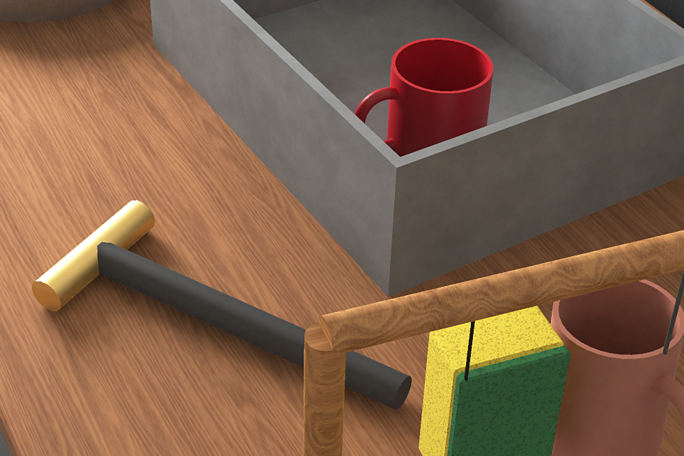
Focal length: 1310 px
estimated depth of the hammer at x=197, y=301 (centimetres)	92.8
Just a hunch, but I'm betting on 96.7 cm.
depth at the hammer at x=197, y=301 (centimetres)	92.8
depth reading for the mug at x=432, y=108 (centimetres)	102.5
